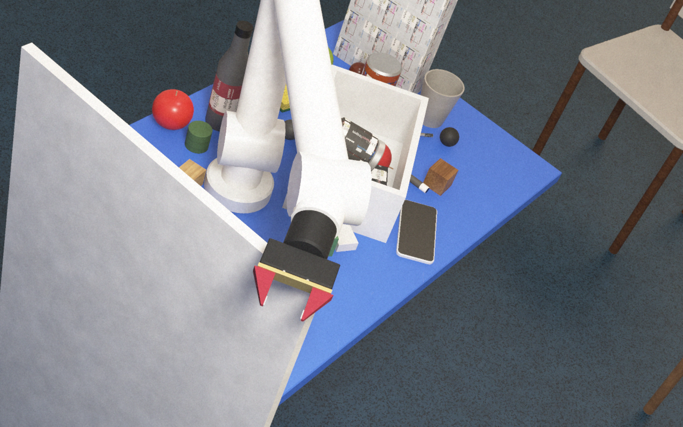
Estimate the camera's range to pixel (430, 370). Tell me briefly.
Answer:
Depth: 9.4 ft.
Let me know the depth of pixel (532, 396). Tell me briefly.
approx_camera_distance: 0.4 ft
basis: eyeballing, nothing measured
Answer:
I'd say 9.5 ft.
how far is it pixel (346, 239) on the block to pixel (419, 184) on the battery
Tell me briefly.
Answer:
Somewhere around 0.8 ft.
